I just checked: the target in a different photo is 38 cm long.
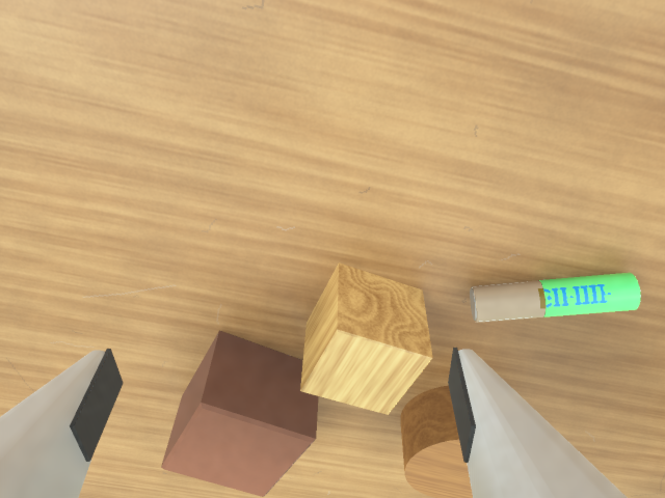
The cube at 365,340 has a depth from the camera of 13.6 cm.
